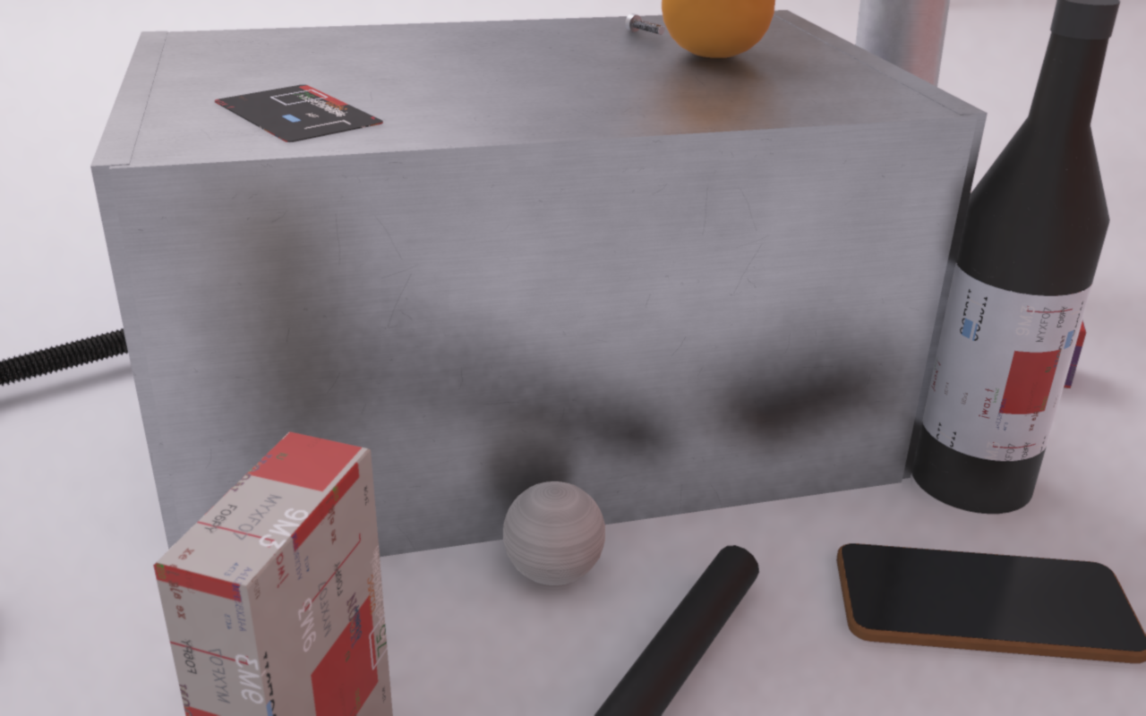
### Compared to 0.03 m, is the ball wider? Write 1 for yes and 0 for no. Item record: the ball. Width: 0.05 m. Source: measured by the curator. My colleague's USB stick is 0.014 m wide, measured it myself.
1

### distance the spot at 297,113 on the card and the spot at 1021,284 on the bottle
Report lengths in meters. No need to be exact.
0.37

